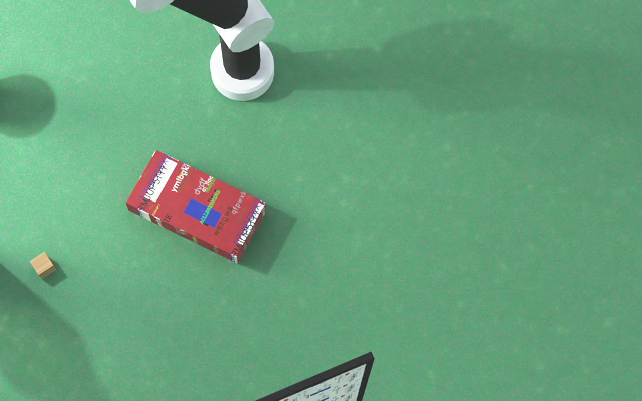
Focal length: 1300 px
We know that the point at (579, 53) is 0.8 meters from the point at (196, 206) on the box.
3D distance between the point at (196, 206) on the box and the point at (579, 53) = 0.8 meters
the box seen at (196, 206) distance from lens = 2.4 meters
